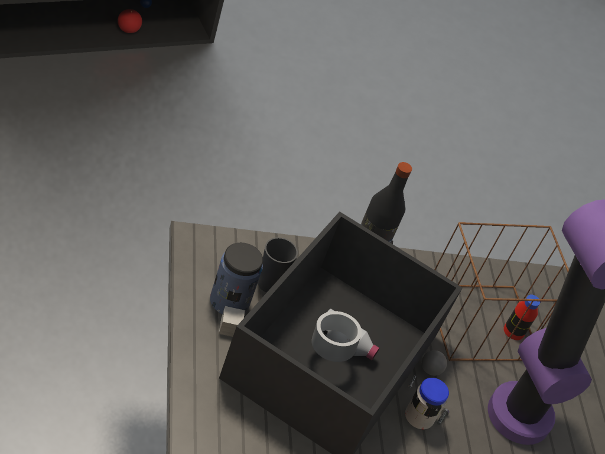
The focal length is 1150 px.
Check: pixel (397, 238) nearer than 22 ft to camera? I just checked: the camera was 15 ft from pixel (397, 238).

yes

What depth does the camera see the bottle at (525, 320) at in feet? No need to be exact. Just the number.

10

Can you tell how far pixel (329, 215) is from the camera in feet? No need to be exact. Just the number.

15

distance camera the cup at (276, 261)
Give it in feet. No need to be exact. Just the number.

10

